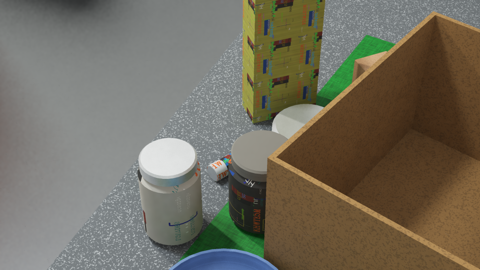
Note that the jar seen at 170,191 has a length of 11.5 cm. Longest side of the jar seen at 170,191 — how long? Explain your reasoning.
True span ≈ 11.5 cm (given)
No estimate is needed, so the answer is 11.5 cm.
